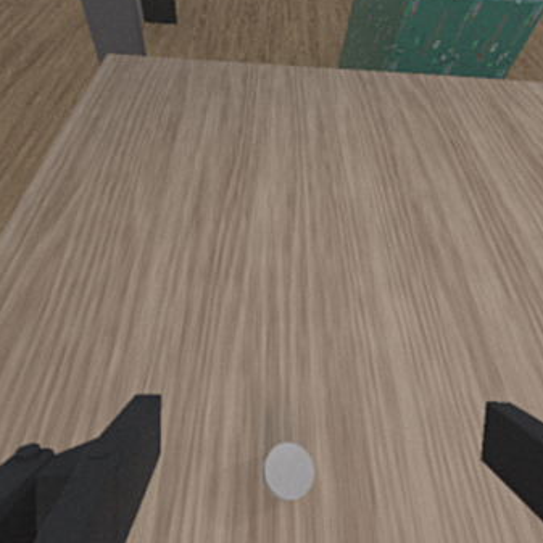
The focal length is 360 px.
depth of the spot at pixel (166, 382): 13.5 inches
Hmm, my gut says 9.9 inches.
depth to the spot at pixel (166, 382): 13.5 inches
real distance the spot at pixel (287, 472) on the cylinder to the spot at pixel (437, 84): 29.1 inches
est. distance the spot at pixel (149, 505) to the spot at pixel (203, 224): 11.7 inches
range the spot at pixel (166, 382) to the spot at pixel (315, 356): 5.8 inches
